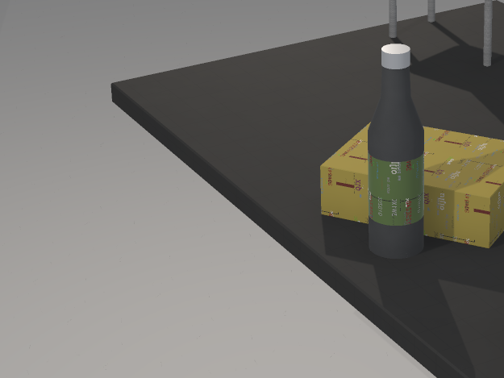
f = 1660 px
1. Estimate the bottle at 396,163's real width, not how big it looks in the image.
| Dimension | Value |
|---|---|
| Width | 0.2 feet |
0.2 feet
